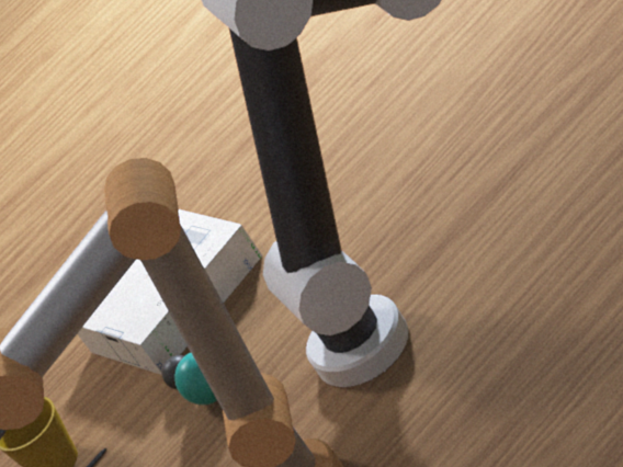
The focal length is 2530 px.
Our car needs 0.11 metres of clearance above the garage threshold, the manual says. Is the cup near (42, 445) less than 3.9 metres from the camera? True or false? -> true
